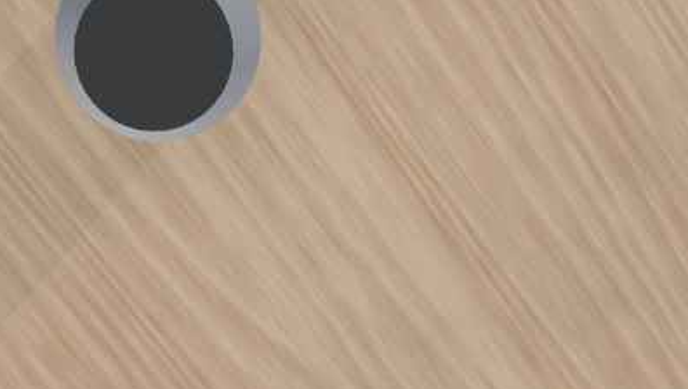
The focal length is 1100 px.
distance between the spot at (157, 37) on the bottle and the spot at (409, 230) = 13 centimetres
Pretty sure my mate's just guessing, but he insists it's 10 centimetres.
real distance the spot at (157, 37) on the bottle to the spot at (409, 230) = 13 centimetres
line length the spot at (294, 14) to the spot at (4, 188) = 9 centimetres
